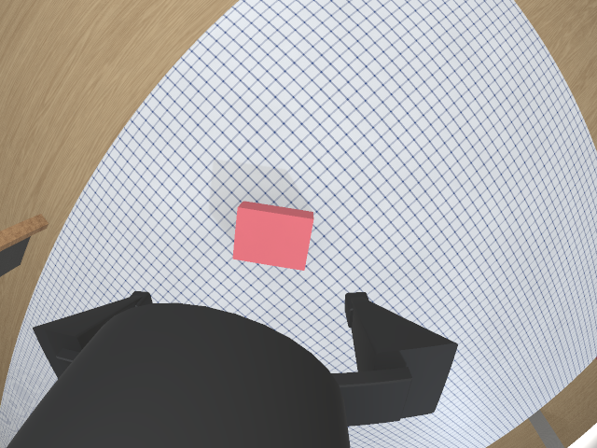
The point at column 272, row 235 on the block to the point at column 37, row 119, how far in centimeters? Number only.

166.1

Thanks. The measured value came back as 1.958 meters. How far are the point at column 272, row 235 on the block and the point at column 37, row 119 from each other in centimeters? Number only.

195.8

